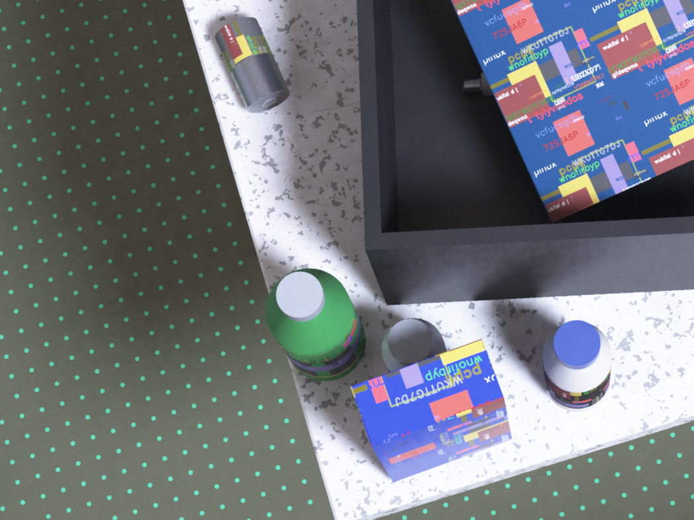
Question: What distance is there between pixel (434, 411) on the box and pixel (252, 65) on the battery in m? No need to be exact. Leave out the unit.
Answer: 0.3

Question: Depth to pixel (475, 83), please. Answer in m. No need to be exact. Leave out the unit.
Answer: 1.7

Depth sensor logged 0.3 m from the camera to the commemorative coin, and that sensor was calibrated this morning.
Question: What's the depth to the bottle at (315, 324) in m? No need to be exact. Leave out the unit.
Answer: 1.5

